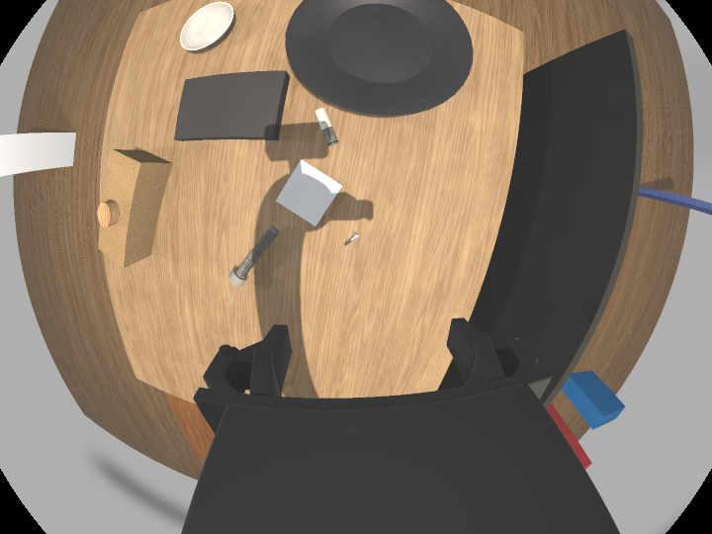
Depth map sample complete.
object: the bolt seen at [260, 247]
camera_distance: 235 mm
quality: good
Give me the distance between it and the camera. 235 mm.
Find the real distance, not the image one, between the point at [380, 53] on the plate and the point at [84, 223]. 1743 mm.
